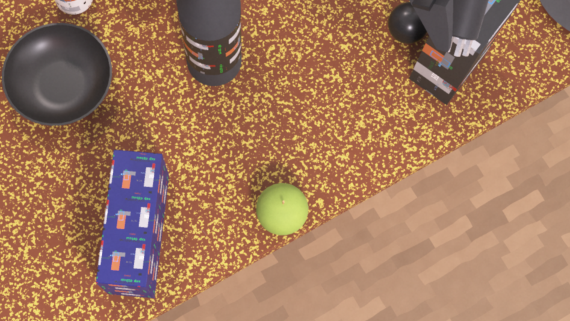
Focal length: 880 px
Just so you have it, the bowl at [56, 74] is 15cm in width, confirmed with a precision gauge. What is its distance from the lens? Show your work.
Actual size = 15.0 cm (as stated)
Edges: (2, 74), (111, 74)
Apparent size = 111 - 2 = 109 px
Distance = focal length · actual size / apparent size = 880 · 15.0 / 109 = 121.1 cm
